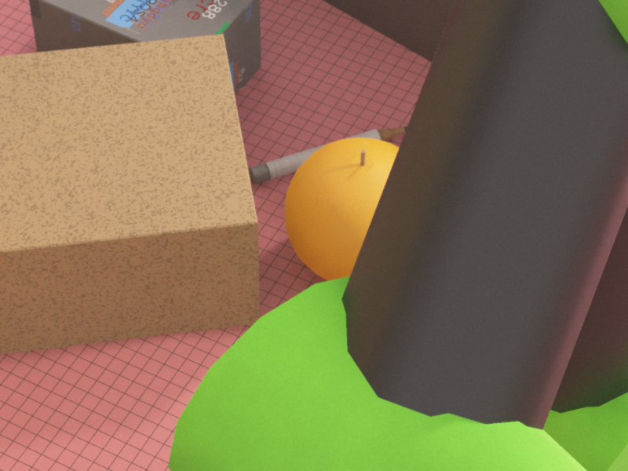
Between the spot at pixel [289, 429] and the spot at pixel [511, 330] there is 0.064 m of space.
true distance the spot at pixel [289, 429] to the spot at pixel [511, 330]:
0.064 m
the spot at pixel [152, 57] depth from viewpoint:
0.846 m
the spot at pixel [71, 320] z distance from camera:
0.804 m
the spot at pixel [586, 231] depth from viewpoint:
0.41 m
